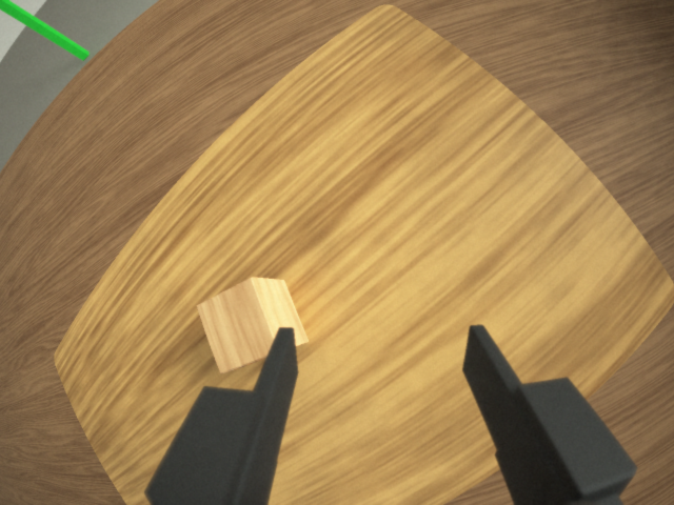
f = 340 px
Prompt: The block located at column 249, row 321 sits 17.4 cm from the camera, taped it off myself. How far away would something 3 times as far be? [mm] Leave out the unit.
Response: 522

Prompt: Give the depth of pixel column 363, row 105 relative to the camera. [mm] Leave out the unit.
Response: 215

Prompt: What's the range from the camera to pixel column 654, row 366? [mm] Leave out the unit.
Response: 141

